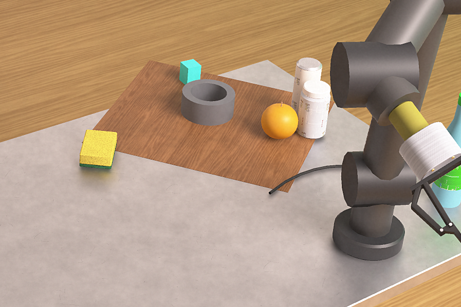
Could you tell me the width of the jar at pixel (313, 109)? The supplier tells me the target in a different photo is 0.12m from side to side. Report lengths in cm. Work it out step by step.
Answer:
Distance from the camera ≈ 259.4 cm
Opposite edges: (299, 107), (327, 111)
Size in pixels = √((327 − 299)² + (111 − 107)²) = 28 px
Focal length ≈ 1280 px
Actual size = distance from the camera × size in pixels / focal length = 259.4 × 28 / 1280 = 5.7 cm
